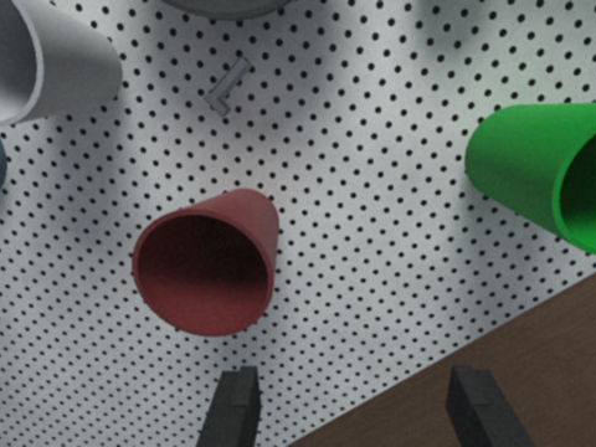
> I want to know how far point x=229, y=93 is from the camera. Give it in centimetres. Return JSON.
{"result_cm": 23.7}
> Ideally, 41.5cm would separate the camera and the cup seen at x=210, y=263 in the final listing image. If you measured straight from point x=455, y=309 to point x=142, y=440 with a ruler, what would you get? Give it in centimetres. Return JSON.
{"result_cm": 35.6}
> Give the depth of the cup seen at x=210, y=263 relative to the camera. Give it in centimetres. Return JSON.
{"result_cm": 24.3}
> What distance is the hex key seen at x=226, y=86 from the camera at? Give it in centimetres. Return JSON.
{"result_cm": 22.7}
